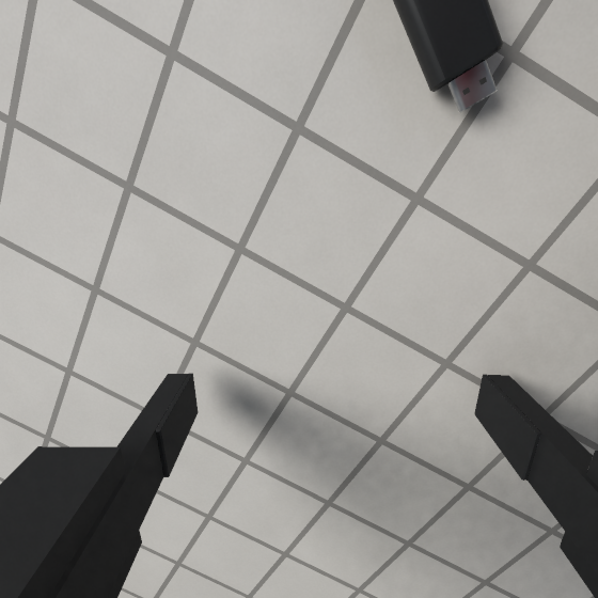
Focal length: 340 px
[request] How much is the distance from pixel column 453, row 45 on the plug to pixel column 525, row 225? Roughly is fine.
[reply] 2 inches
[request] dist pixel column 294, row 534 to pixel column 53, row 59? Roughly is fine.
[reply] 7 inches
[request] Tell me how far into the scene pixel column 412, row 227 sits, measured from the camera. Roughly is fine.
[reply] 4 inches
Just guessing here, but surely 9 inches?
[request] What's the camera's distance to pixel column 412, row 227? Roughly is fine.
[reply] 4 inches
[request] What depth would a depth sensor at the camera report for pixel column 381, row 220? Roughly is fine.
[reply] 4 inches
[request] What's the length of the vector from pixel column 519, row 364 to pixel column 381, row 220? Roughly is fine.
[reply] 2 inches
